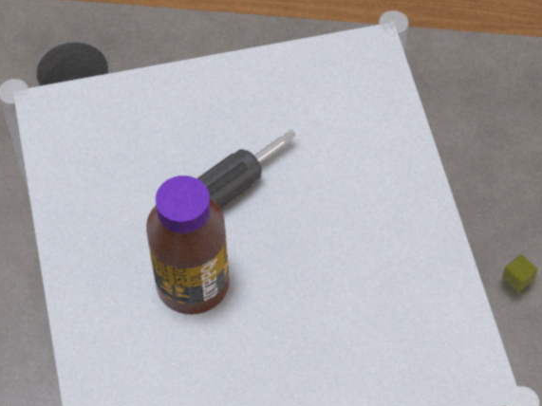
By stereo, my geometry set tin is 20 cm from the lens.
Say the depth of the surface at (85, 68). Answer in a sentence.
Its depth is about 121.1 cm.
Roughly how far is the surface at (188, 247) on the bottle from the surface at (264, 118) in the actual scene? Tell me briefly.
Approximately 16.5 cm.
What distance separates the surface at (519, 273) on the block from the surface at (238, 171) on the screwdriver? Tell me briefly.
About 37 cm.
